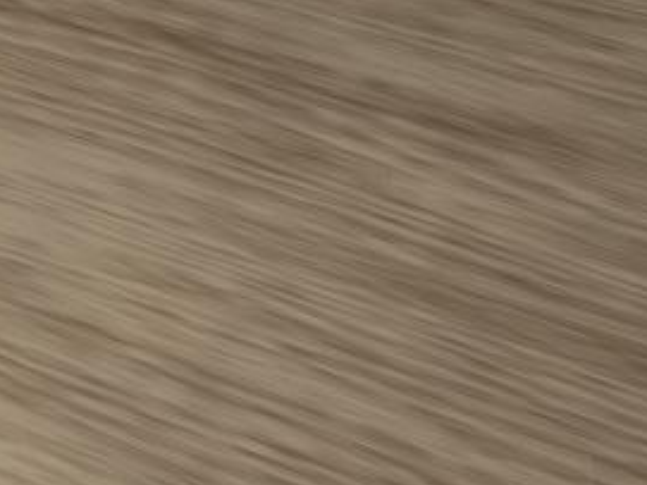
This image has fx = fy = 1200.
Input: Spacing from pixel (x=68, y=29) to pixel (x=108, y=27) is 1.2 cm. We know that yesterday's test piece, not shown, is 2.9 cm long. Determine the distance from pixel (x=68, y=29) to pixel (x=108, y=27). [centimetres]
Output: 1.2
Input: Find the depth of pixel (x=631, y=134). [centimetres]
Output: 32.4
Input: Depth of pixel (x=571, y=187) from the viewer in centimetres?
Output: 31.7
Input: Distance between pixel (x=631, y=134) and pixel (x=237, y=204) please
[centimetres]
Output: 10.4
